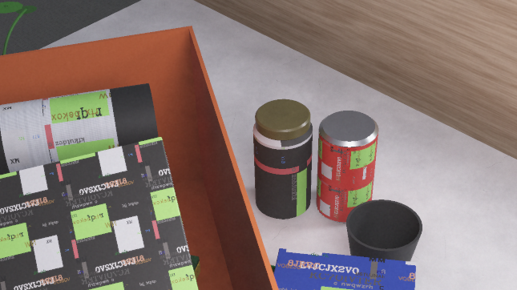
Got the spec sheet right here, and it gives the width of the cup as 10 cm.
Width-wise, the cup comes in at 10 cm.
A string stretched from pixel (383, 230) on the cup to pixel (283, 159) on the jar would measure 17.7 cm.
